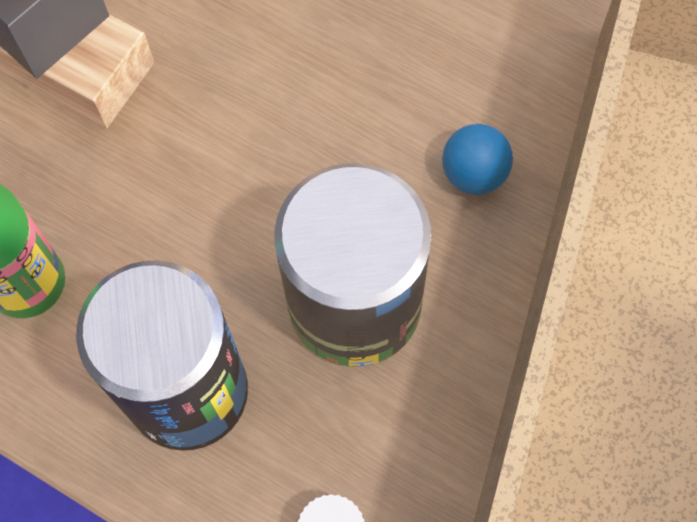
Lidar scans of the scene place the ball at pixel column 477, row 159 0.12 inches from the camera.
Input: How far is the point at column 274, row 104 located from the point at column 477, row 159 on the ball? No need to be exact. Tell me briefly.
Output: About 5 inches, straight-line.
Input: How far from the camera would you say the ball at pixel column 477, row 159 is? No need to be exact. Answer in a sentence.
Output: It looks closer to 25 inches, so I'd double-check that 0.12 inches.
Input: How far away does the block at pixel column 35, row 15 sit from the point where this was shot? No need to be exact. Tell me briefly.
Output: Looks like 24 inches.
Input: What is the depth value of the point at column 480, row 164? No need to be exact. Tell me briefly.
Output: Roughly 25 inches from the viewpoint.
